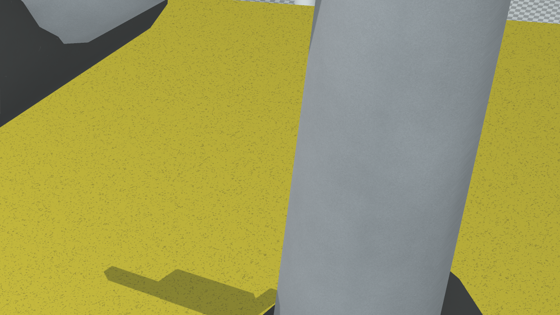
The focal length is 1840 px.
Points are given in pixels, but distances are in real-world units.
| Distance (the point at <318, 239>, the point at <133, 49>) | 70.3 cm |
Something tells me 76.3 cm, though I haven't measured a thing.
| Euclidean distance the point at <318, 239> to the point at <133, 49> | 70.3 cm |
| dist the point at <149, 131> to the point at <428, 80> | 67 cm |
